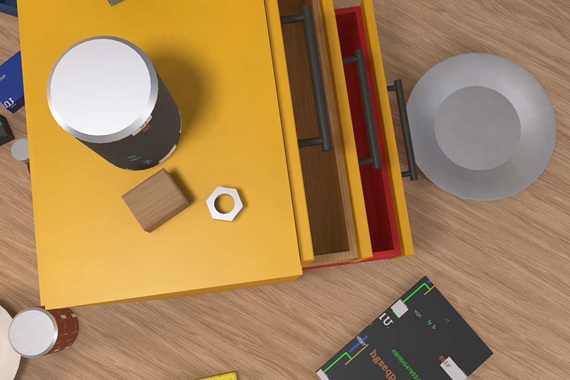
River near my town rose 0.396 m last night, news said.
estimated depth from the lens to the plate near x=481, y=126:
1.115 m.
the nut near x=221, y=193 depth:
0.512 m.
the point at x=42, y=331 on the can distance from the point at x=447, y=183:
0.683 m.
